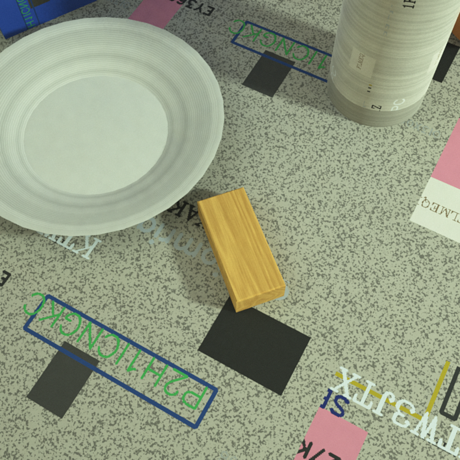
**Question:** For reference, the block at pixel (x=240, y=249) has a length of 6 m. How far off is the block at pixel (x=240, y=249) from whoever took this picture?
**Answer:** 31.3 cm

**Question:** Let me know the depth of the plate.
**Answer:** 36.1 cm

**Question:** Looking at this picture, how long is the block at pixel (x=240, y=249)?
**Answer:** 6 m can't be right. It looks like about 6 cm.

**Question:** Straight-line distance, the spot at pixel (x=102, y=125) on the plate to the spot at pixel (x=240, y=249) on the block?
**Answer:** 11.4 cm

